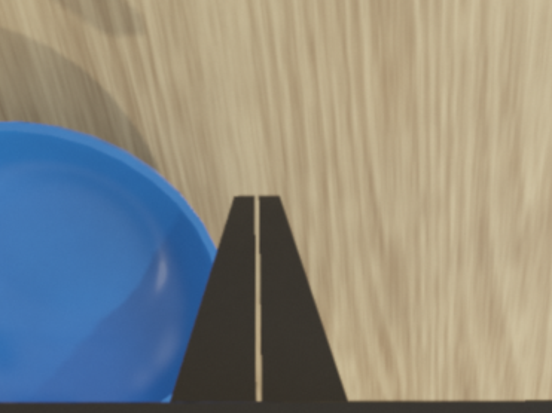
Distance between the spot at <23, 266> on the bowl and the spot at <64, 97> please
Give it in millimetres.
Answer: 78 mm
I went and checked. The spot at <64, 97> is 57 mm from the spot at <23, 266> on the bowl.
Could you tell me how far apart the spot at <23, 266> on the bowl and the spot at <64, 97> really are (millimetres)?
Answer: 57 mm
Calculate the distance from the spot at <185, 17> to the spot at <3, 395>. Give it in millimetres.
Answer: 128 mm
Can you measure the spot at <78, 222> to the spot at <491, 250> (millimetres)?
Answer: 129 mm
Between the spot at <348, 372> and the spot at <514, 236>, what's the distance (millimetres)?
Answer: 74 mm
